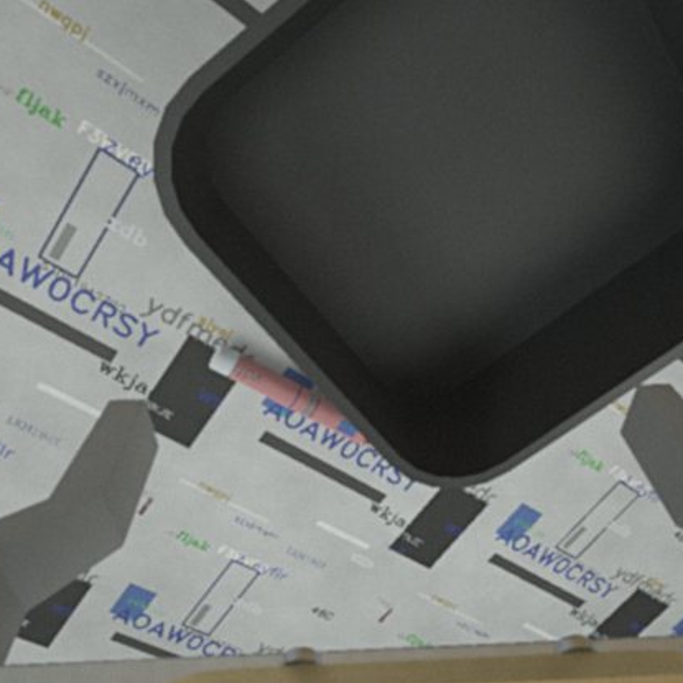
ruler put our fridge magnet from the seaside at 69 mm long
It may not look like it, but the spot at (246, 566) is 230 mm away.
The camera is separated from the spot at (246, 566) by 230 mm.
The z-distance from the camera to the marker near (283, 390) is 188 mm.
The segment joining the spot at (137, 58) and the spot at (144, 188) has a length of 37 mm.
